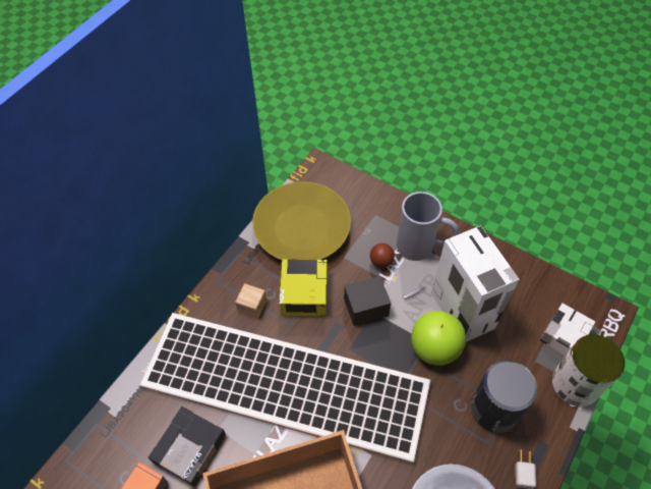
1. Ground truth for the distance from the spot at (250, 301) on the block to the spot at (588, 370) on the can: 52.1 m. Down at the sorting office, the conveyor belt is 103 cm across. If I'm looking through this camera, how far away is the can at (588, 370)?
Approx. 92.3 cm.
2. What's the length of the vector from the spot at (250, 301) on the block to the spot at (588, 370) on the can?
That 52.1 m doesn't fit this picture. I'd estimate 52.1 cm.
